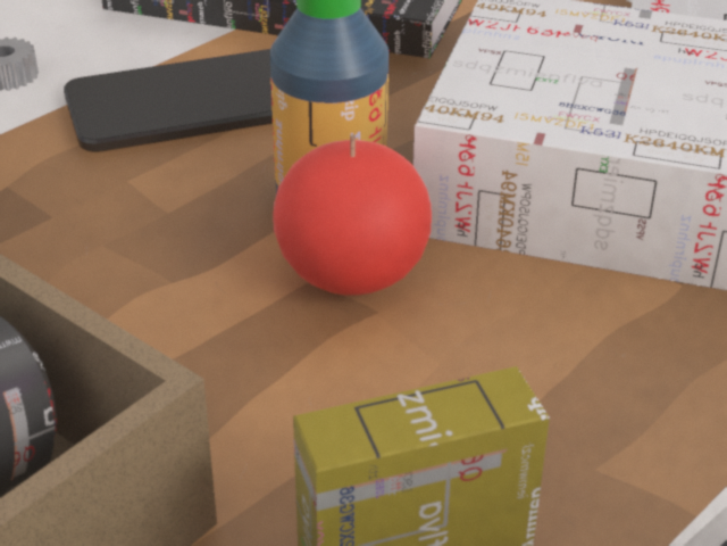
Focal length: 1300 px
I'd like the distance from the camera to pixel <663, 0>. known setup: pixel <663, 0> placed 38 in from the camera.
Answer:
38 in
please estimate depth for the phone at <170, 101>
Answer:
~34.4 in
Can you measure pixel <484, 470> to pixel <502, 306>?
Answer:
~8.3 in
